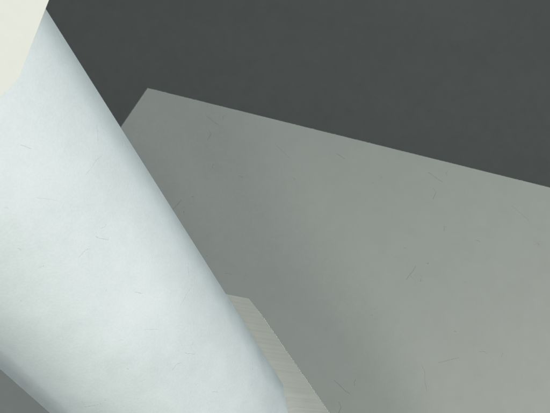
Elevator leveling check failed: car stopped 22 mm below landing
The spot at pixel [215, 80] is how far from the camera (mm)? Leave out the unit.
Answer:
1780
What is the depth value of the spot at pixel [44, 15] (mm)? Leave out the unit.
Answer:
289
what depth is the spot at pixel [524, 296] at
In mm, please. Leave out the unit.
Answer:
727
